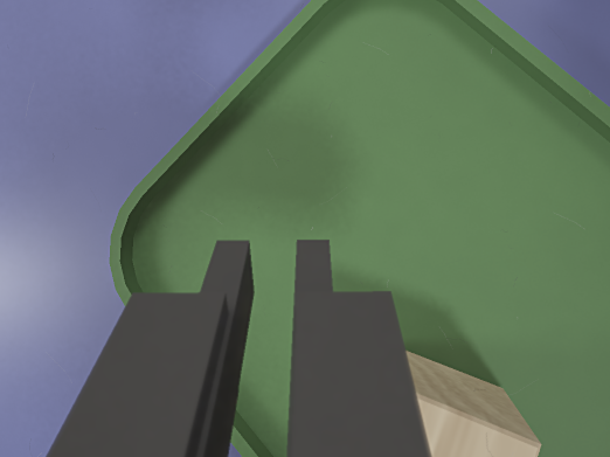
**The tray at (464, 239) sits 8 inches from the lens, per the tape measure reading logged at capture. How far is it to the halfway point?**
4 inches.

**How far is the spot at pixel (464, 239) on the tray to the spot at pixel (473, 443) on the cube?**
About 3.5 inches.

